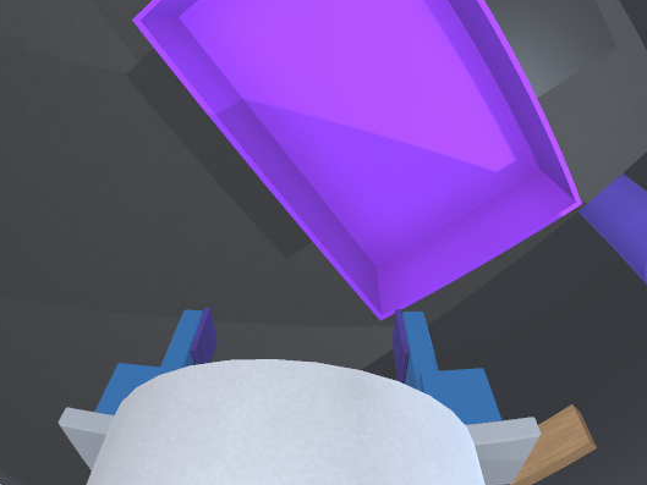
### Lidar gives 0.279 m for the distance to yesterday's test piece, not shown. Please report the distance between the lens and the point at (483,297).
1.448 m

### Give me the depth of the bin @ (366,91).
0.333 m

